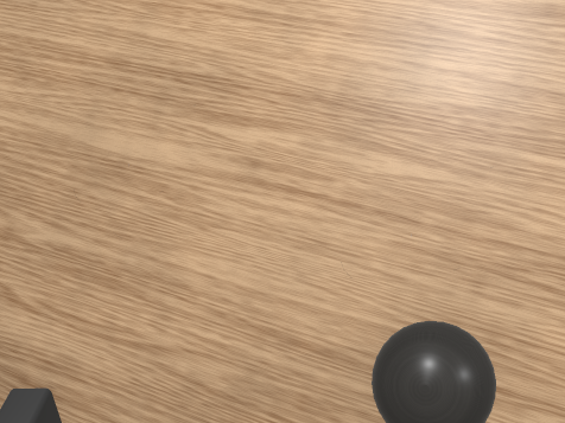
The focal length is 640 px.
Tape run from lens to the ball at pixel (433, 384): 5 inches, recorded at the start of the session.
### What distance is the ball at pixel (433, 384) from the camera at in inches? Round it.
5 inches

